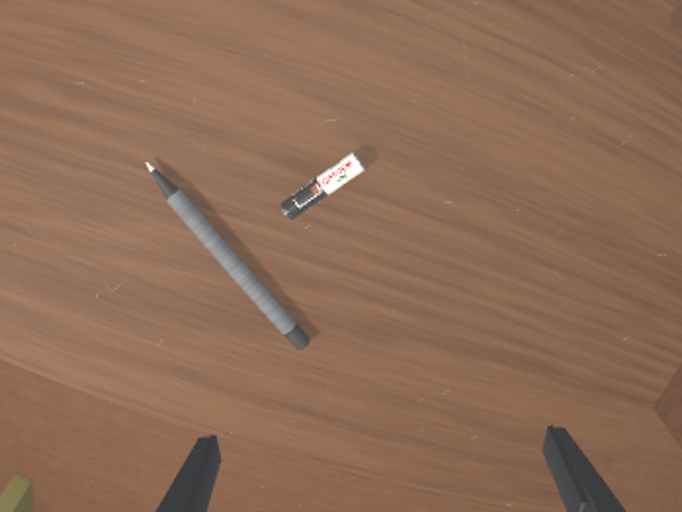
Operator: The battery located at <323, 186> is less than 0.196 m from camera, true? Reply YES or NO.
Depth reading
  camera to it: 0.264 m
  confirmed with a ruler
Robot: NO
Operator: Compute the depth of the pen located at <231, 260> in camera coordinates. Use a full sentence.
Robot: The pen located at <231, 260> has a depth from the camera of 0.28 m.
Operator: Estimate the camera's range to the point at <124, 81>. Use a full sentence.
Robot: Seen from the camera, the point at <124, 81> lies at a depth of 0.257 m.
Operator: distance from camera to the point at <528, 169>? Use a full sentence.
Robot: The z-distance from the camera to the point at <528, 169> is 0.268 m.
